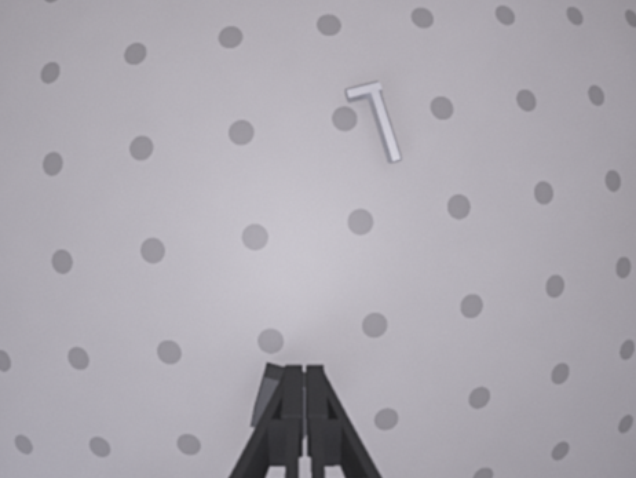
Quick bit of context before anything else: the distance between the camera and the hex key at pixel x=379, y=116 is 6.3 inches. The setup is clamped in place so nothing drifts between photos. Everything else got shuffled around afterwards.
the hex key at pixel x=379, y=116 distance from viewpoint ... 6.3 inches
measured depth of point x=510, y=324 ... 6.7 inches
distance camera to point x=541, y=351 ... 6.7 inches
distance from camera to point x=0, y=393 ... 6.2 inches
